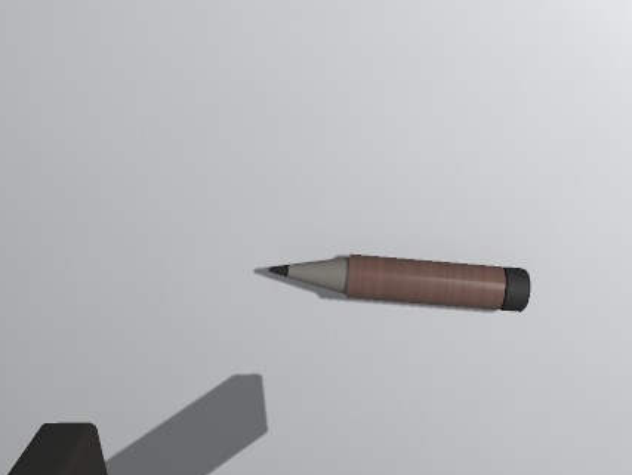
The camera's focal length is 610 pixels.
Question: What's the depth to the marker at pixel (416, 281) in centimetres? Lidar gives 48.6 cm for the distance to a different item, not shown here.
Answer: 21 cm

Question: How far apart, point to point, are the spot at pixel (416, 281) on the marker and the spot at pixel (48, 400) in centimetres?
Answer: 16 cm

